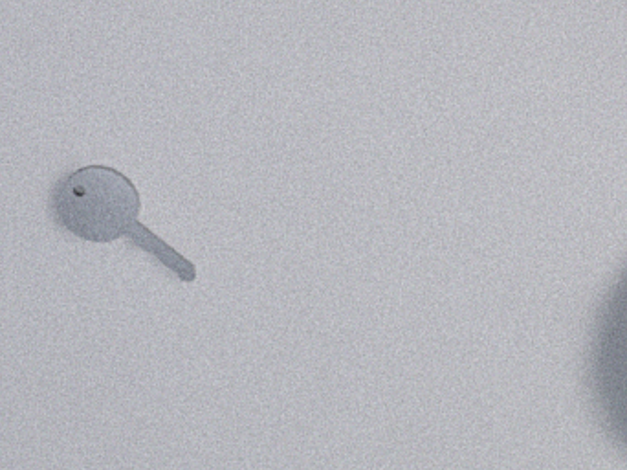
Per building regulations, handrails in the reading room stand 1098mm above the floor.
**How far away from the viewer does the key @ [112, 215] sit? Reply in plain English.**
The range from the camera to the key @ [112, 215] is 301mm.

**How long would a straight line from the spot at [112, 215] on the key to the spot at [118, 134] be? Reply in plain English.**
Taking depth into account, the spot at [112, 215] on the key and the spot at [118, 134] are 28mm apart.

